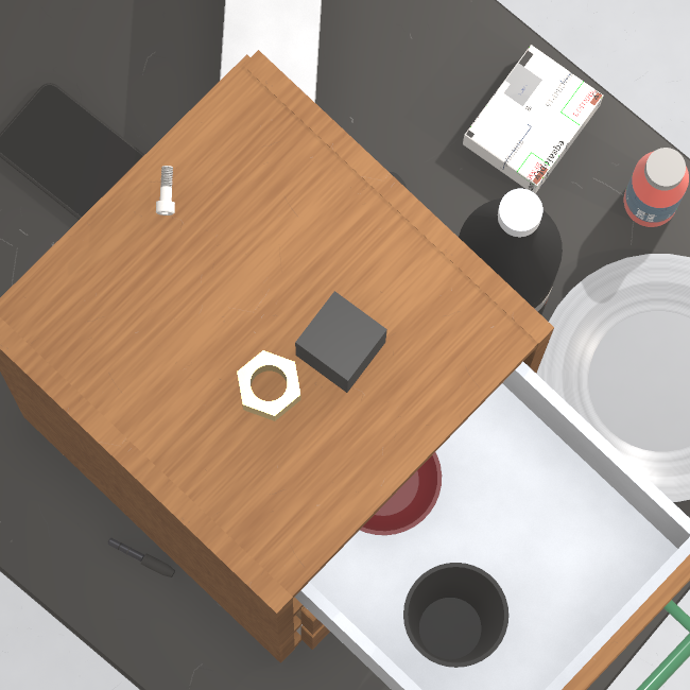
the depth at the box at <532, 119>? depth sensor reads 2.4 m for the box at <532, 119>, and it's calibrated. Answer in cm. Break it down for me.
Depth = 240.0 cm (given)
So the depth is 240.0 cm.
